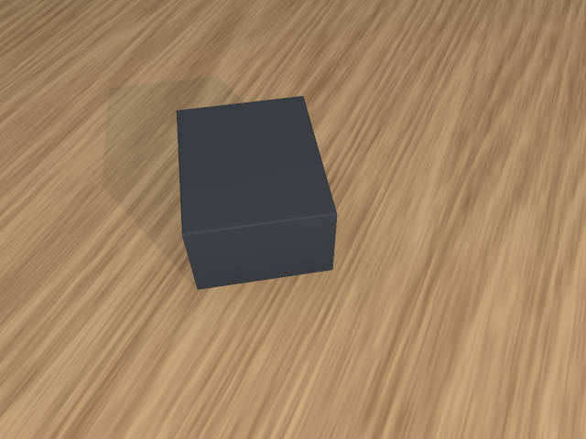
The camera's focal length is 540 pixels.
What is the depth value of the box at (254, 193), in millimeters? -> 248 mm
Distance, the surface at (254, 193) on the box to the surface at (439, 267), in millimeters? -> 104 mm
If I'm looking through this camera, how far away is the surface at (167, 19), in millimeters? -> 430 mm
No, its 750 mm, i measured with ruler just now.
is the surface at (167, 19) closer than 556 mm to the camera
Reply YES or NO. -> NO
